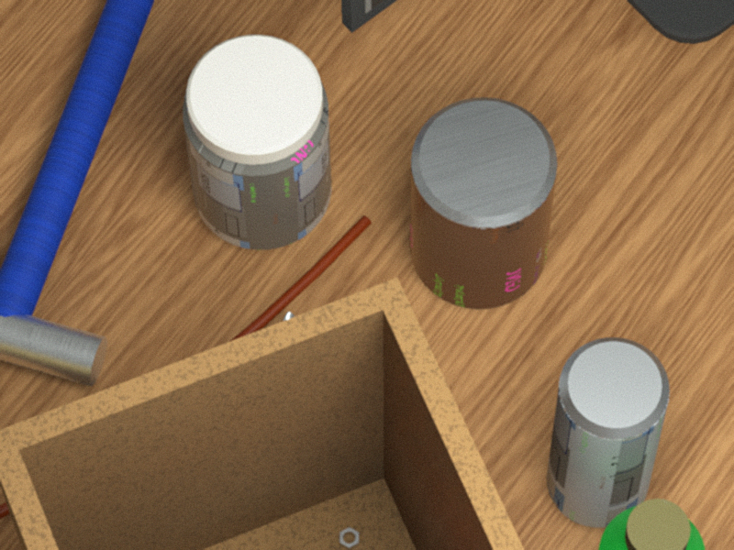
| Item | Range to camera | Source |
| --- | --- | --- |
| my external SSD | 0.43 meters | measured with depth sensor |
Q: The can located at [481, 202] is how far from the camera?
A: 1.49 meters
